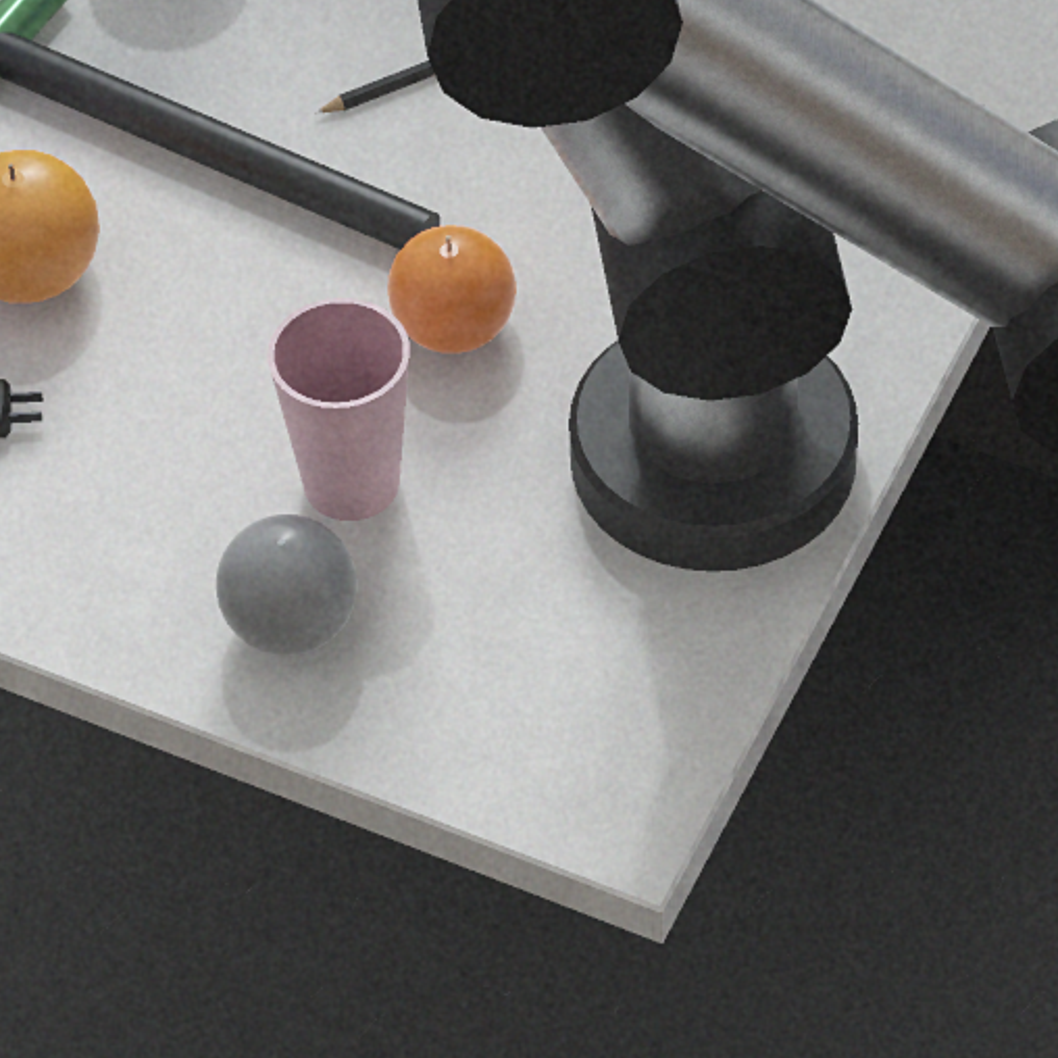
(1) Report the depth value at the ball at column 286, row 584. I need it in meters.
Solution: 2.06 m
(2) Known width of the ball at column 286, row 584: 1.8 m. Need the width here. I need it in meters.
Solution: 1.8 m can't be right. It looks like about 0.06 m.
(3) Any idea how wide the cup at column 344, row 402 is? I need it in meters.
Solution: 0.06 m
